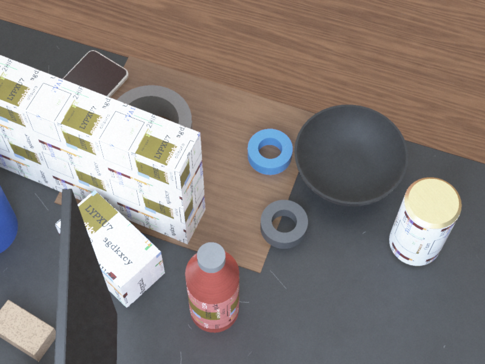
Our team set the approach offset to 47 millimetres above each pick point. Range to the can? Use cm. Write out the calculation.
Real size ≈ 6.4 cm
Edges: (399, 209), (449, 234)
Apparent size = √((449 − 399)² + (234 − 209)²) = 56 px
Focal length ≈ 890 px
Depth = focal length × real size / apparent size = 890 × 6.4 / 56 = 101.7 cm
